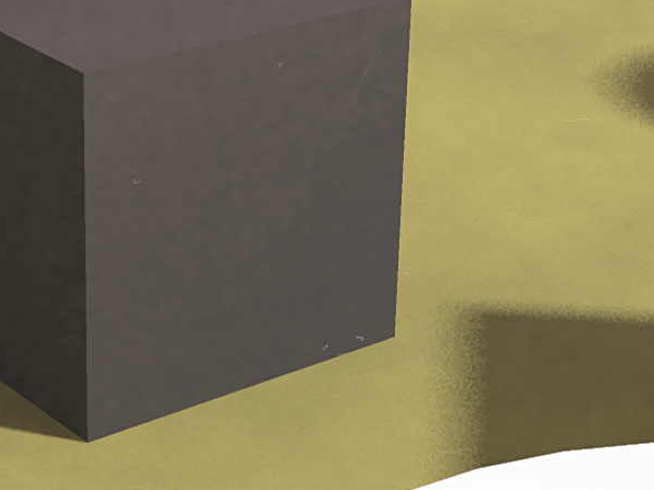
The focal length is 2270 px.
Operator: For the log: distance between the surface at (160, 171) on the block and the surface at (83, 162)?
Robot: Around 0.015 meters, point to point.
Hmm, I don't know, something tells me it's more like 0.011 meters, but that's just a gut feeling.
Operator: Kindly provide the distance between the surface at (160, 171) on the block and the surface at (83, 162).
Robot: They're about 0.015 meters apart.
